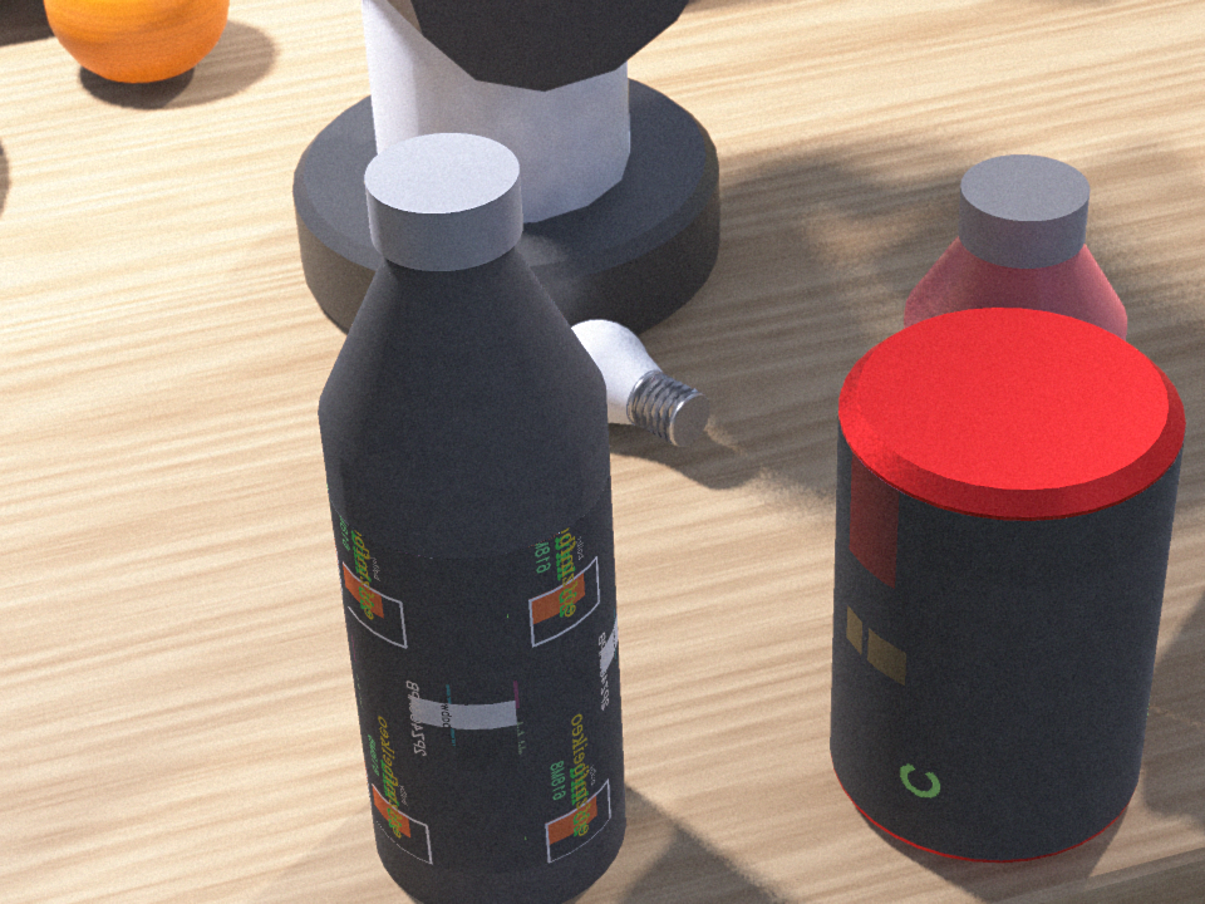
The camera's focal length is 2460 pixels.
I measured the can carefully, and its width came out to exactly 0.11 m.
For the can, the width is 0.11 m.
